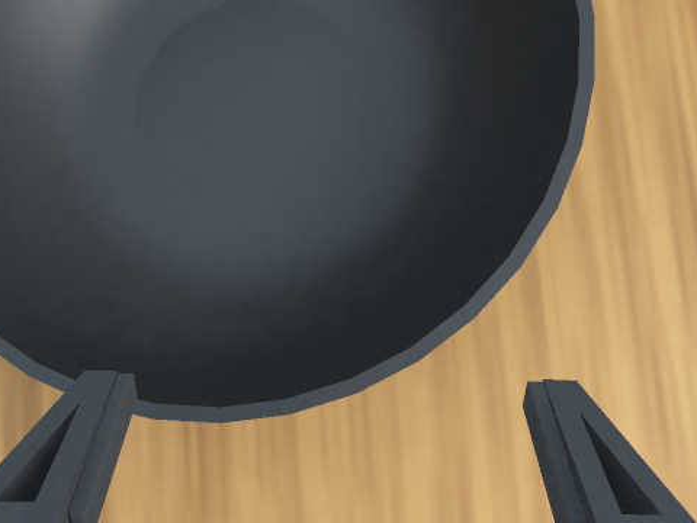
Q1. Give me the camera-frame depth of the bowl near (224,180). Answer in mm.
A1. 201 mm

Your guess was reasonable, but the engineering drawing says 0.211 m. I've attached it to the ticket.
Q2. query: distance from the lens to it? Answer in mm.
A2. 211 mm

